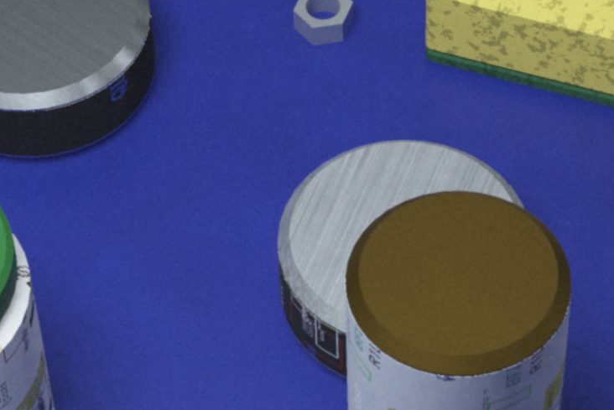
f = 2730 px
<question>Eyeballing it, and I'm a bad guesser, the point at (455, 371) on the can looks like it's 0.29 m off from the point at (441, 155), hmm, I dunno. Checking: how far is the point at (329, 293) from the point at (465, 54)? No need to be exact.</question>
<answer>0.13 m</answer>
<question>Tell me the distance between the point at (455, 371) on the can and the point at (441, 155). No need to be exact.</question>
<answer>0.17 m</answer>
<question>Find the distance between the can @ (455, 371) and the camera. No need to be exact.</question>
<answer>0.77 m</answer>
